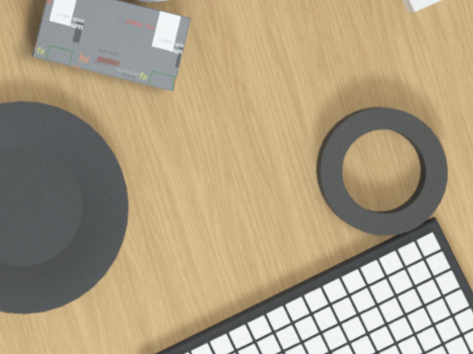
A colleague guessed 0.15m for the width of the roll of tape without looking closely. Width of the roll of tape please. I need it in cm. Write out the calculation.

Depth ≈ 168.4 cm
Edge pixels: (316, 171), (447, 171)
Size in pixels = 447 - 316 = 131 px
Focal length ≈ 1860 px
True size = depth · size in pixels / focal length = 168.4 · 131 / 1860 = 11.9 cm
